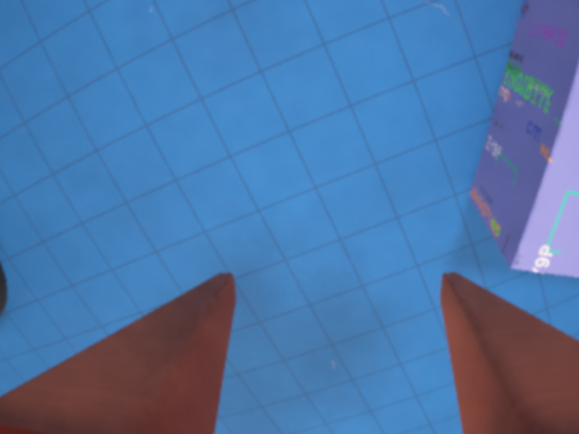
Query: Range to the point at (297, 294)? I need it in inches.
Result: About 11.4 inches.
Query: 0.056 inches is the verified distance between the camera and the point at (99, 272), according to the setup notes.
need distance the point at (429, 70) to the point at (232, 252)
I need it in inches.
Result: About 5.4 inches.
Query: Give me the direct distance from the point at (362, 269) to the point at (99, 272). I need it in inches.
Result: About 5.9 inches.
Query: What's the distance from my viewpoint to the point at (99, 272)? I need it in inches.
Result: About 11.5 inches, going by the photo. Is 0.056 inches a typo?
